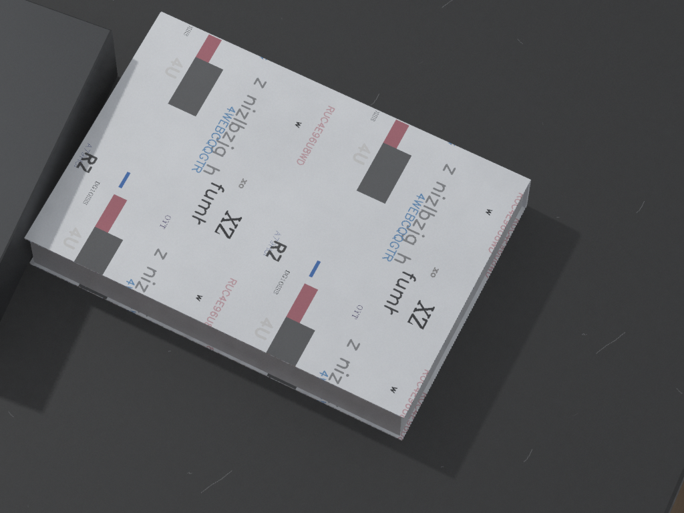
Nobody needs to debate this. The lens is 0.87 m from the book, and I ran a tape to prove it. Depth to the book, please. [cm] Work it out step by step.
Distance ≈ 87.0 cm, as given
Answer: 87.0 cm
